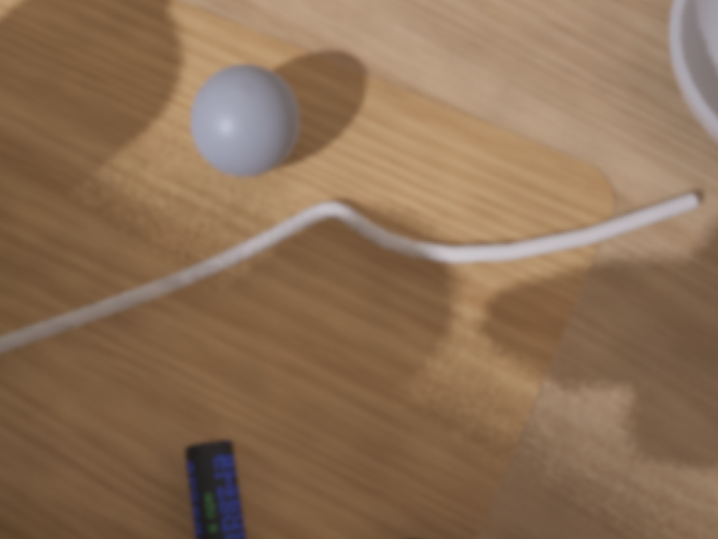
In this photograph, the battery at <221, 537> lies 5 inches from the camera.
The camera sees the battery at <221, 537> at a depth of 5 inches.
